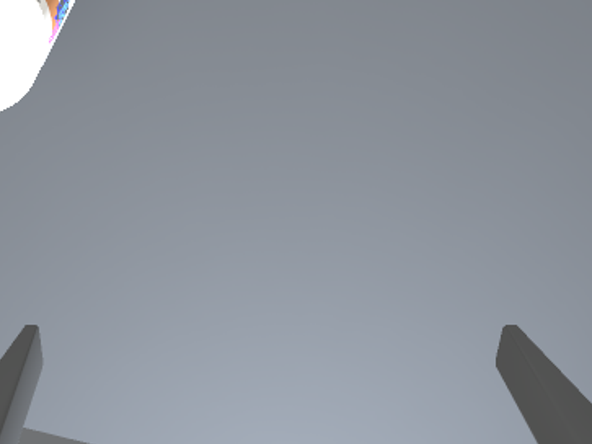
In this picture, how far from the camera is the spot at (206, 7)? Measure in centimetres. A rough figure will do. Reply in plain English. About 37 cm.
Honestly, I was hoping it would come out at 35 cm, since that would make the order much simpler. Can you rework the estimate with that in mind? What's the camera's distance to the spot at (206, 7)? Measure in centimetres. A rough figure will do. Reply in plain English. It's roughly 37 cm from the lens.
